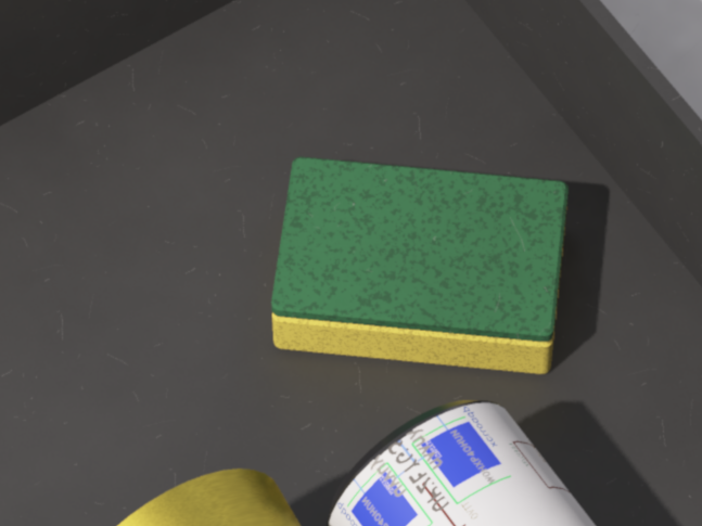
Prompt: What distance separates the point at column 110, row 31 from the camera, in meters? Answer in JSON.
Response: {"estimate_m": 1.19}

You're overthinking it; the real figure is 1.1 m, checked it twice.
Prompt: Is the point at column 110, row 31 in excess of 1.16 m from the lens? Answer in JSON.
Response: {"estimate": false}

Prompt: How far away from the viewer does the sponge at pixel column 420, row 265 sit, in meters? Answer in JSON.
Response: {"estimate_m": 1.05}

